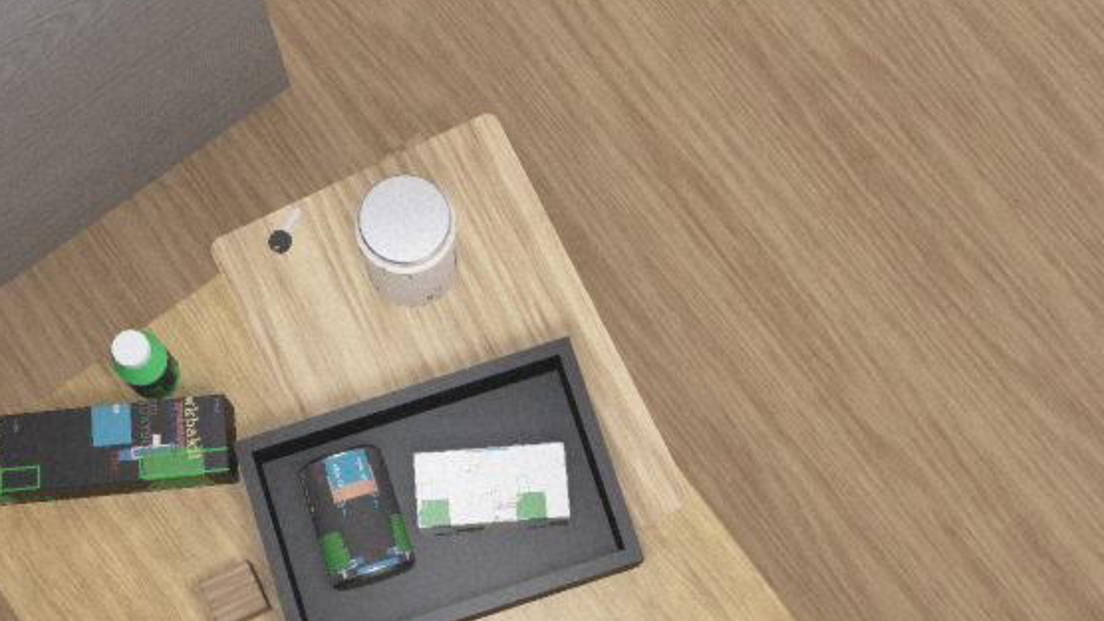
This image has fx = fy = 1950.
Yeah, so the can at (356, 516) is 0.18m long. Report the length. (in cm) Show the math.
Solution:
Real span = 18.0 cm, as given
So the length is 18.0 cm.
